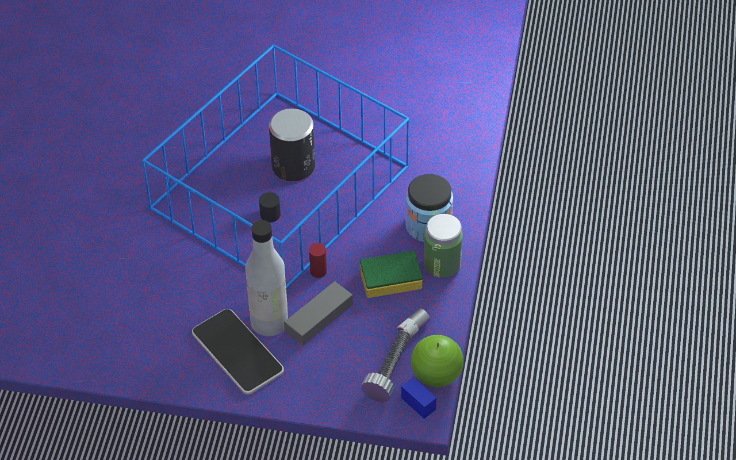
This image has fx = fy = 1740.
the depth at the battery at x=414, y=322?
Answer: The battery at x=414, y=322 sits about 2.73 m away.
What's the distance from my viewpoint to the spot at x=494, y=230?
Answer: Its depth is about 3.87 m.
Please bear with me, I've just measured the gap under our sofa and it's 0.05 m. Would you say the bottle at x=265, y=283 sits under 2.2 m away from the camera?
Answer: No
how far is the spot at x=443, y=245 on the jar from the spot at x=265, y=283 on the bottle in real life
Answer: Around 0.3 m, point to point.
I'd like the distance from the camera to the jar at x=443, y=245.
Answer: Depth: 2.75 m.
